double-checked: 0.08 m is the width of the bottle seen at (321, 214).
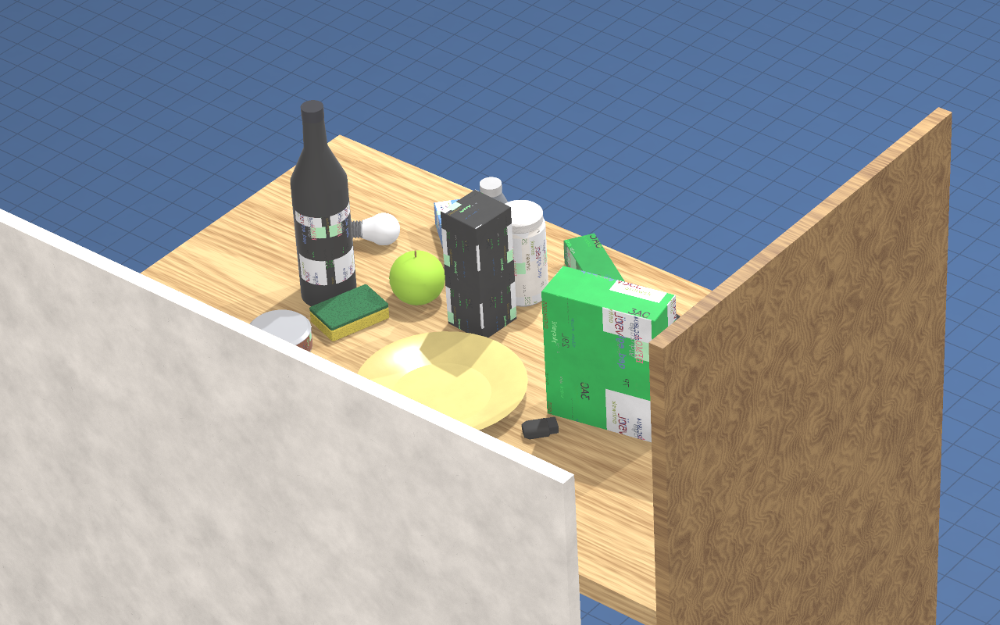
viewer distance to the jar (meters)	5.13
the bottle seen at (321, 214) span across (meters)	0.08
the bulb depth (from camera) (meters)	5.3
